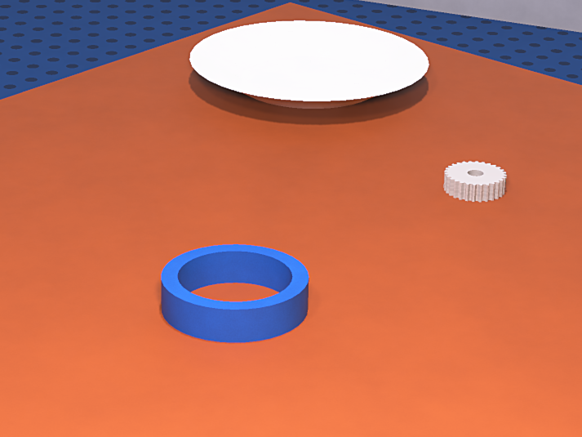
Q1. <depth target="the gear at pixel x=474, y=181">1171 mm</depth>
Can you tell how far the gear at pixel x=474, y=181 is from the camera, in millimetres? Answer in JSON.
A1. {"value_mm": 1171}

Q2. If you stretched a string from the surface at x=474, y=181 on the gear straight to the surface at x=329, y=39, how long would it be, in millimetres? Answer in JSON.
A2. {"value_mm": 287}

